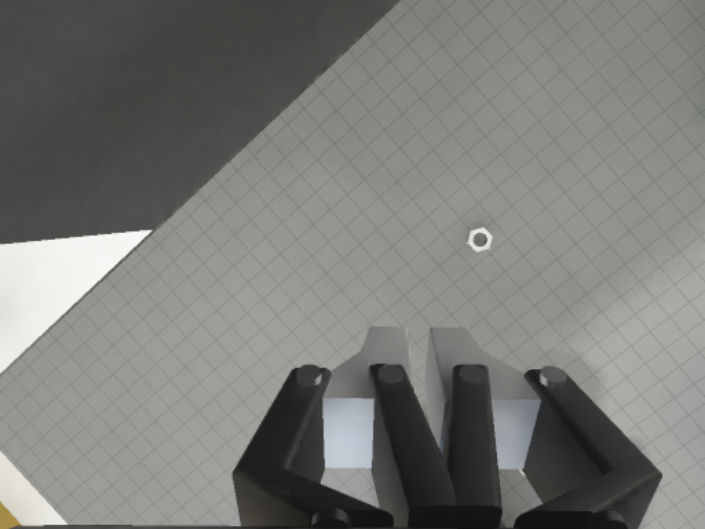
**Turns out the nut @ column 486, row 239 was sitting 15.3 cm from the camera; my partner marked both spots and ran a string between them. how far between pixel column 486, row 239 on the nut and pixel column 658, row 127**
Taking depth into account, pixel column 486, row 239 on the nut and pixel column 658, row 127 are 6.1 cm apart.

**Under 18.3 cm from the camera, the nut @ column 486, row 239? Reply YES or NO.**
YES

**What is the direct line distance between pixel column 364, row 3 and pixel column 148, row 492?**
Measured point to point, pixel column 364, row 3 and pixel column 148, row 492 are 33.5 cm apart.

